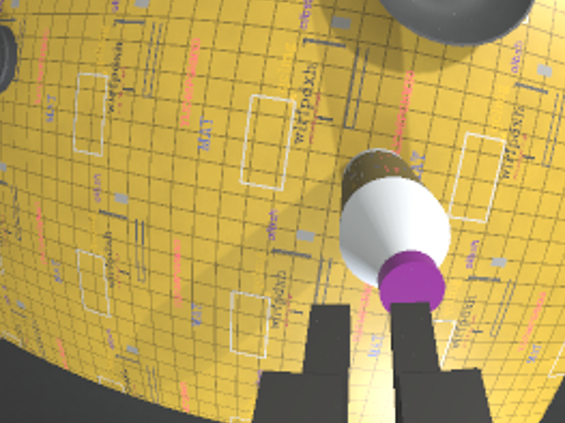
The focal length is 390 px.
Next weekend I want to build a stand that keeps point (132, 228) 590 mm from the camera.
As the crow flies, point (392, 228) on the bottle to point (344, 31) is 219 mm.
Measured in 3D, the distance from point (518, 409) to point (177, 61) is 614 mm.
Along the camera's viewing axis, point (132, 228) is 422 mm out.
